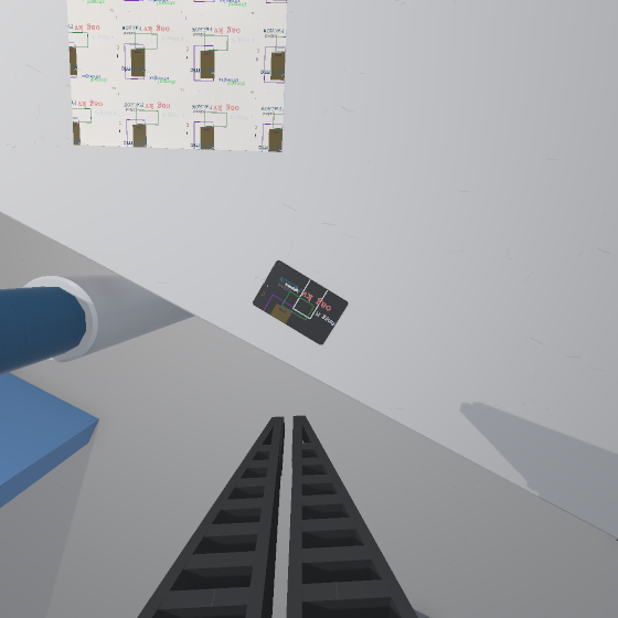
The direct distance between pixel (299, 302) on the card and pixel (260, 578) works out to 25.2 cm.
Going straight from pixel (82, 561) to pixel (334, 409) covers 138.1 cm.
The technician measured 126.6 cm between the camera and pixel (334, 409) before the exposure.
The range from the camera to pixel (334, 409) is 126.6 cm.
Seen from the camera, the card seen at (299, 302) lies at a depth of 31.7 cm.
